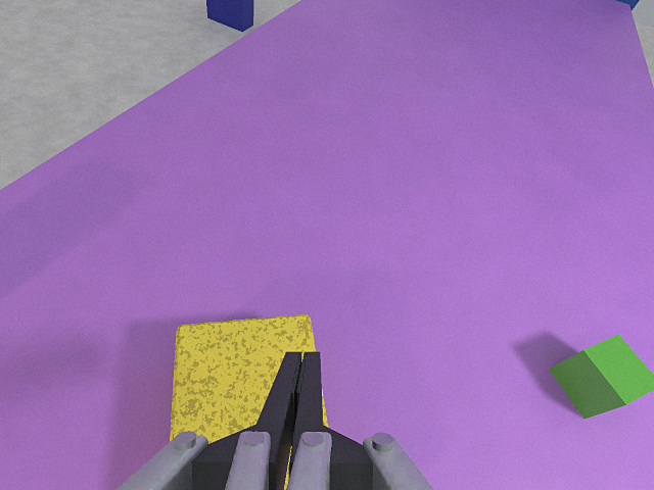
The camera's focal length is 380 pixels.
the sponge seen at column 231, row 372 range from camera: 19.1 centimetres
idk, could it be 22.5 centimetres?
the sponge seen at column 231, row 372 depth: 19.1 centimetres
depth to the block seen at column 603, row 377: 22.6 centimetres
